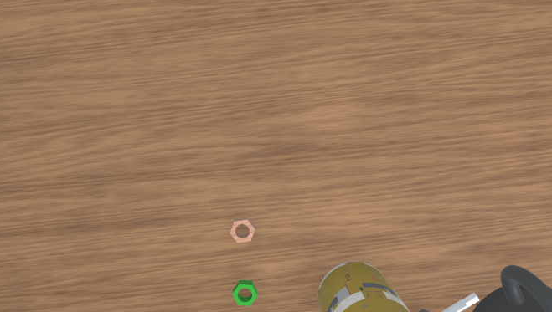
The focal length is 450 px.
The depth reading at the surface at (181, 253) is 0.331 metres.
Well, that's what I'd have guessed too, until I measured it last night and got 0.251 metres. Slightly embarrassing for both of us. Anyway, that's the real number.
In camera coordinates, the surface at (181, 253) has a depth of 0.251 metres.
